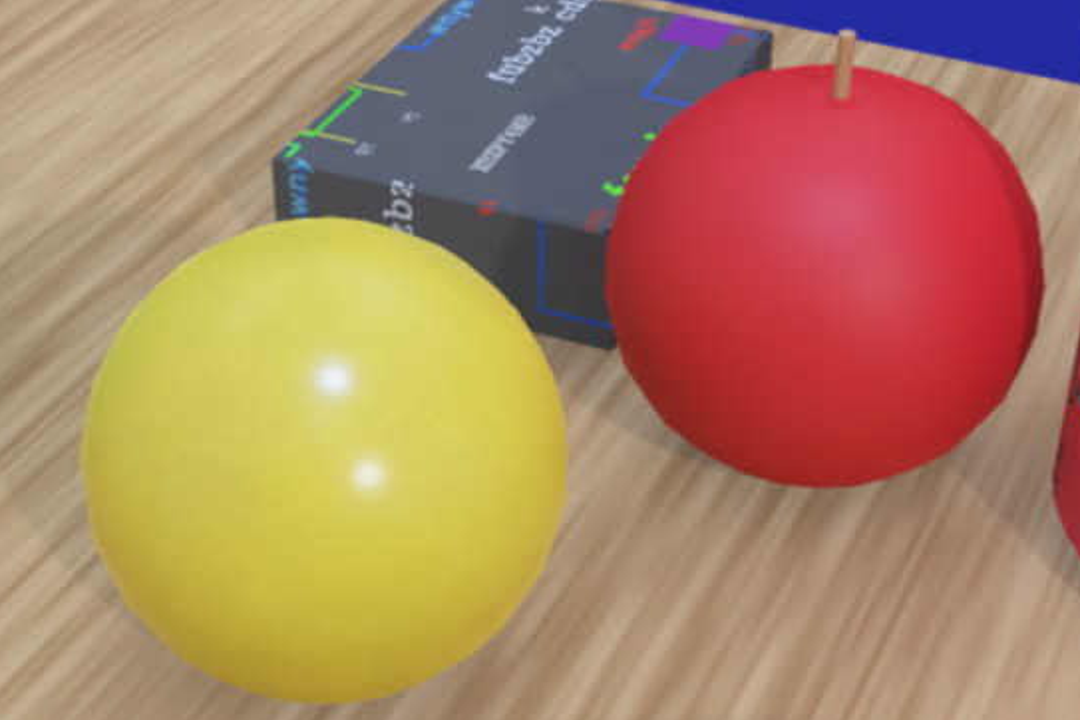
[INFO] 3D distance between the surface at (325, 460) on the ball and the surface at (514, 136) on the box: 14 cm
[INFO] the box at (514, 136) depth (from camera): 38 cm
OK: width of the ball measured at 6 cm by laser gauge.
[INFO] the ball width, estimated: 6 cm
